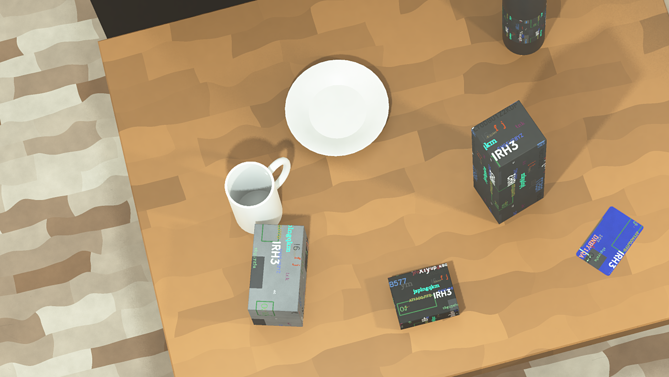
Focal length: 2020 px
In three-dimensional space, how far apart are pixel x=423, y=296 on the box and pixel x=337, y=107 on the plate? 0.31 m.
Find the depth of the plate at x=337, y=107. 2.83 m.
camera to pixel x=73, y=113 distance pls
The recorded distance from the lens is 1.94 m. 1.94 m.
